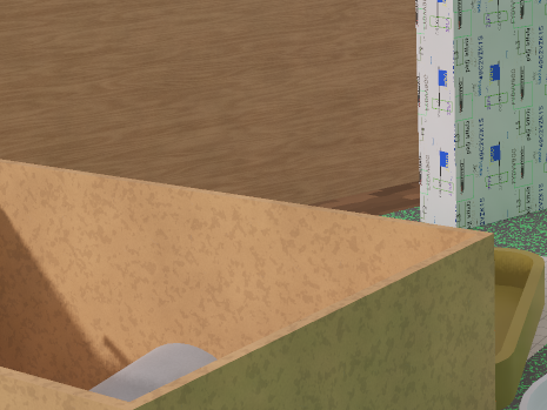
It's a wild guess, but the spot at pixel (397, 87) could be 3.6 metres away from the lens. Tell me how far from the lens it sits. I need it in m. The depth is 4.31 metres.
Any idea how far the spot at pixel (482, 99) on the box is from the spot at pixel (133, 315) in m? It comes to 0.38 metres.
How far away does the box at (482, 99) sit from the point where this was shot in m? Roughly 0.976 metres from the viewpoint.
